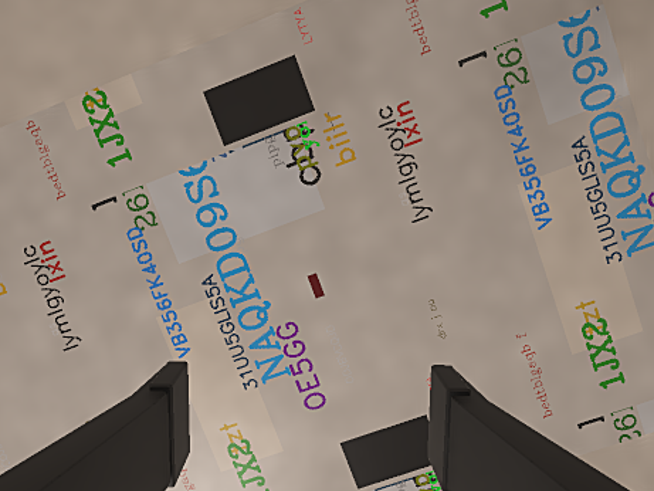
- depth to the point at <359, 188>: 19.5cm
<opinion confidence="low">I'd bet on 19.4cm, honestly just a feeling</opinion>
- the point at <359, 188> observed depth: 19.5cm
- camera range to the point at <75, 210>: 19.4cm
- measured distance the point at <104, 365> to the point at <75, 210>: 6.6cm
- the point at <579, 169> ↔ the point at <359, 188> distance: 8.5cm
